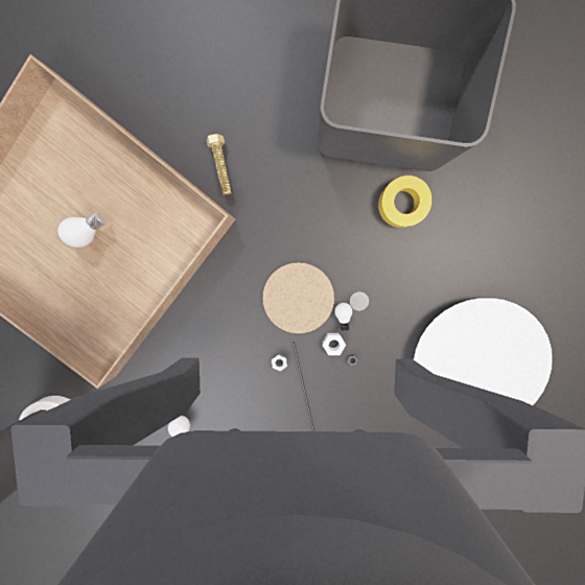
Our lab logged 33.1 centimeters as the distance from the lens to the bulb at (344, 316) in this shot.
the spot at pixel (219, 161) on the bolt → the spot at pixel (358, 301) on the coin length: 21.6 centimeters.
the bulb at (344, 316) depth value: 33.1 centimeters.
